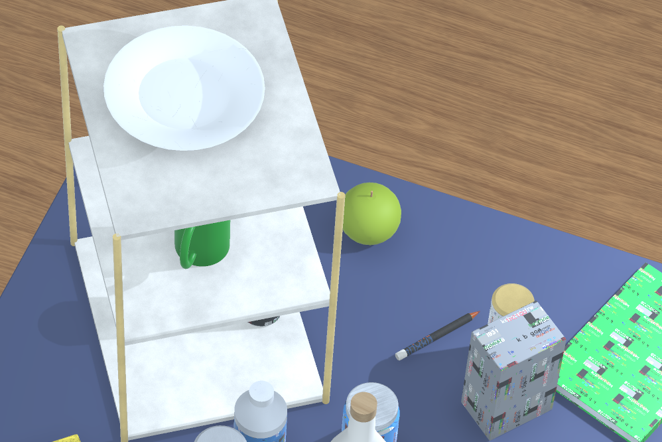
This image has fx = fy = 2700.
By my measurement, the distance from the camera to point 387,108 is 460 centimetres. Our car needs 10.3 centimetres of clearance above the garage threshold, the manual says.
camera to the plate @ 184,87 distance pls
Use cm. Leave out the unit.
311

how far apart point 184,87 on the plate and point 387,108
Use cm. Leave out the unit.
152

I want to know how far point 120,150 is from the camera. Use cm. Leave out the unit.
306

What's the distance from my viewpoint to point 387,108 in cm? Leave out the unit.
460

